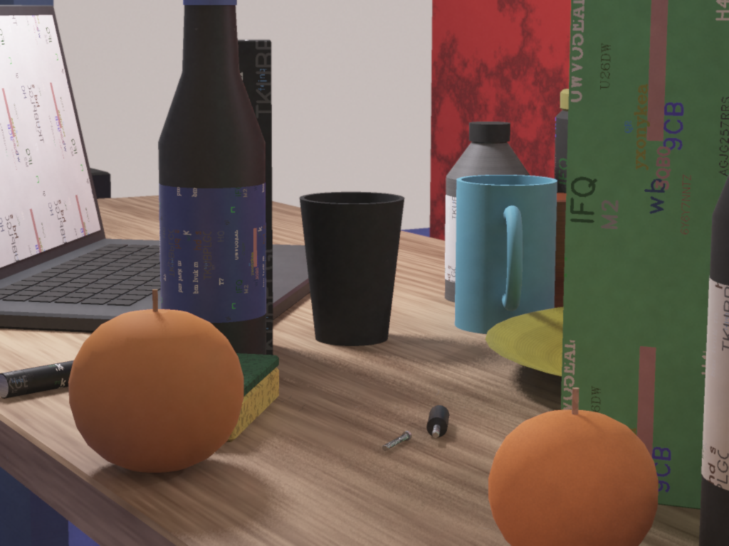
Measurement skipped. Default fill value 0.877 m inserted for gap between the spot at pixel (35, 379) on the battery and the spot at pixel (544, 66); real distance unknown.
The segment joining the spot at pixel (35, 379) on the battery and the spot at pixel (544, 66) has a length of 1.032 m.
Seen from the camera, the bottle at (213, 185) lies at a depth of 0.871 m.
